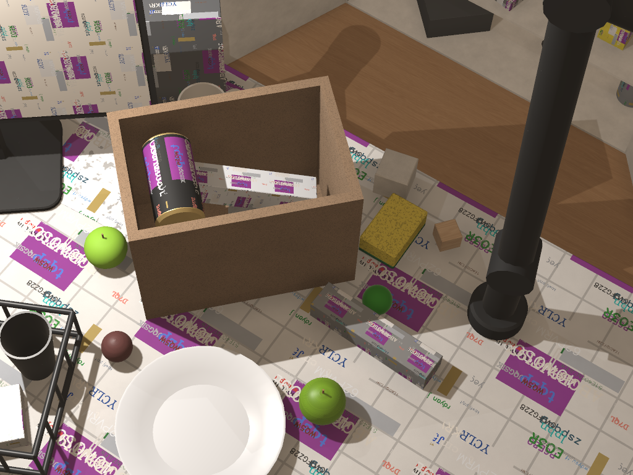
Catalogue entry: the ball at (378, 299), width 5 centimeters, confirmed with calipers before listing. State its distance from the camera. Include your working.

Actual size = 5.0 cm (from the question)
Edges: (366, 290), (390, 306)
Apparent size = √((390 − 366)² + (306 − 290)²) = 29 px
Focal length ≈ 1180 px
Distance from the camera = focal length × actual size / apparent size = 1180 × 5.0 / 29 = 203.4 cm
